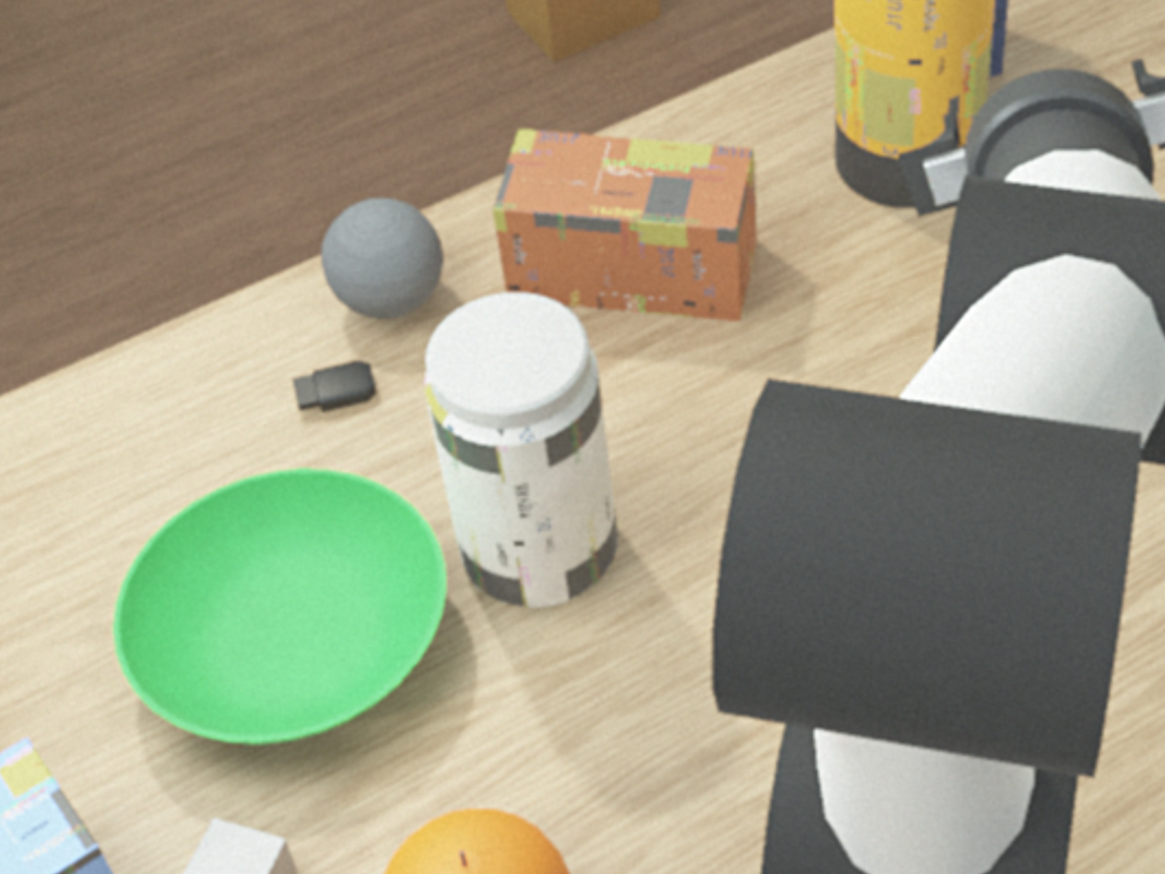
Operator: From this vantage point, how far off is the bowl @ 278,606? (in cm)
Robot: 101.5
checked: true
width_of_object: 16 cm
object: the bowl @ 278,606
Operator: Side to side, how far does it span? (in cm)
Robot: 16
